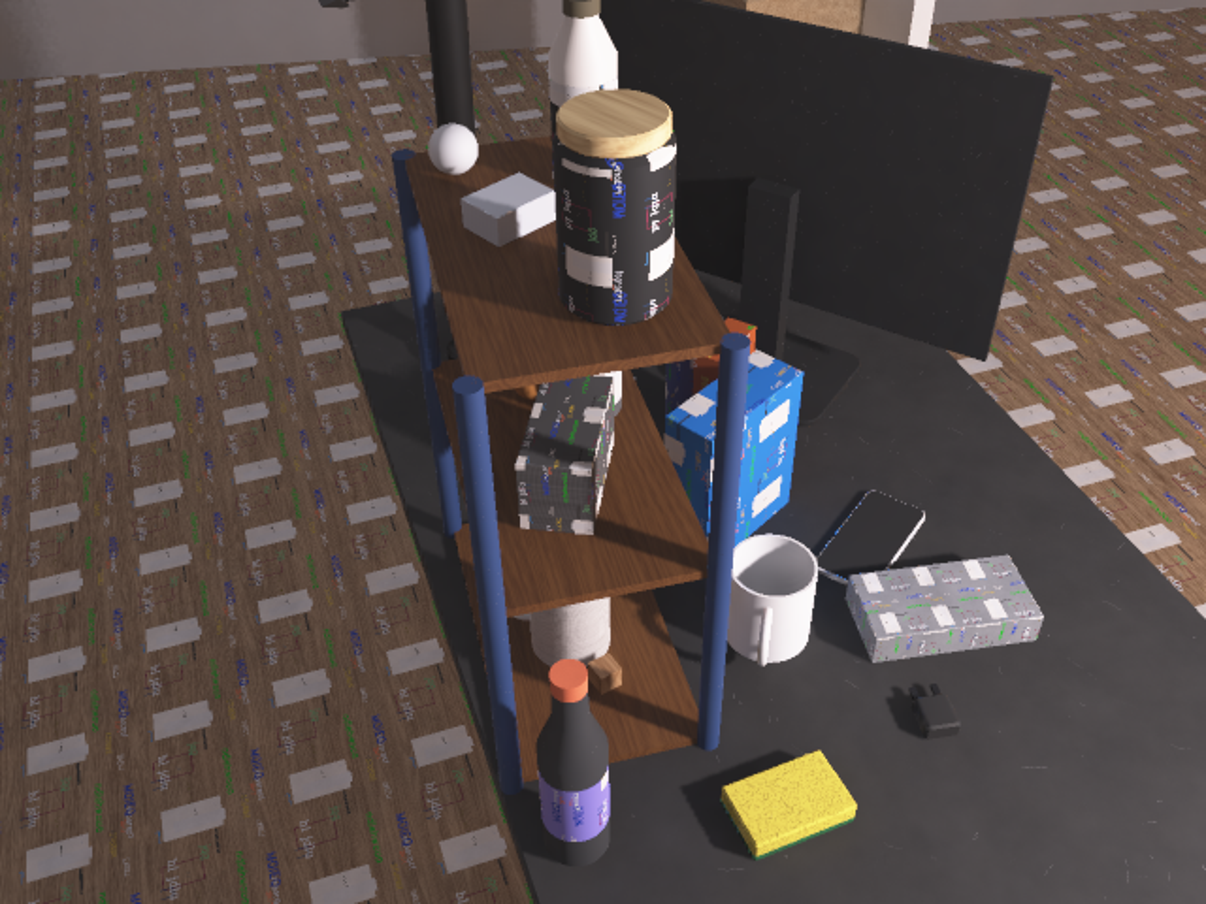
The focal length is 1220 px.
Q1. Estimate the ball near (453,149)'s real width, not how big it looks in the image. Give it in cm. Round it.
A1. 4

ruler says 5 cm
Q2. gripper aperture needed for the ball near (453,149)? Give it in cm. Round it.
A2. 5

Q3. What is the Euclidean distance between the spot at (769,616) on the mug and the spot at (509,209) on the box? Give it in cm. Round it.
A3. 60

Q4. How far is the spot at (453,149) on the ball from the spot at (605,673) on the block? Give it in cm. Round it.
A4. 65

